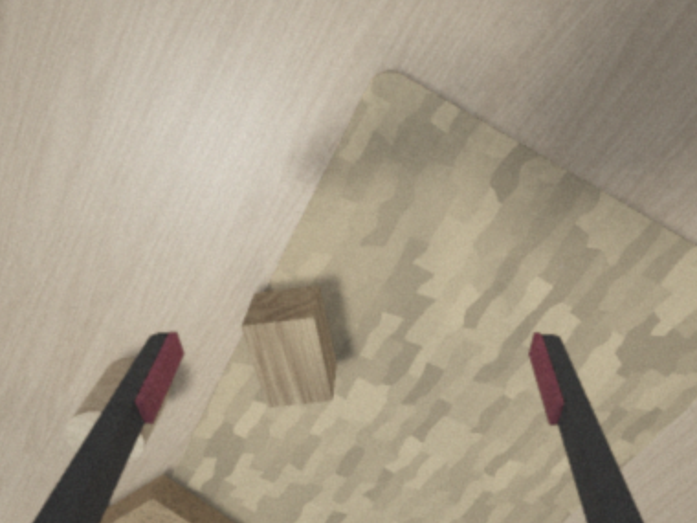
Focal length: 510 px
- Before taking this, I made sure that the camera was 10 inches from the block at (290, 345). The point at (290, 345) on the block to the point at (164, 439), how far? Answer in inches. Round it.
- ~6 inches
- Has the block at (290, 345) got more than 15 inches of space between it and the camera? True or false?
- False
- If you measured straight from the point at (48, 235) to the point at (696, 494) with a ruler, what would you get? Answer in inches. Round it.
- ~18 inches
